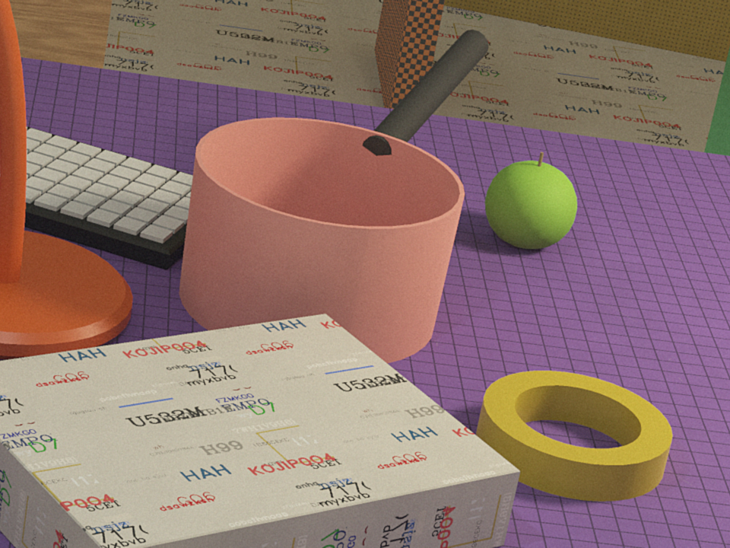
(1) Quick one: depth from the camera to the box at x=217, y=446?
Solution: 1.27 meters
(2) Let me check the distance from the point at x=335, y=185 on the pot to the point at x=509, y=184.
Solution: 0.14 meters
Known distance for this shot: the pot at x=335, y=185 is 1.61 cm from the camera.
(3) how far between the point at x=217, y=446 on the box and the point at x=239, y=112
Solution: 0.61 meters
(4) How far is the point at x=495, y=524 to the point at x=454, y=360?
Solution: 0.23 meters
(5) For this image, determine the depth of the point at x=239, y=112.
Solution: 1.85 meters
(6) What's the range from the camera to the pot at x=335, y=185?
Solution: About 1.61 meters, going by the photo. Is 1.61 cm a typo?
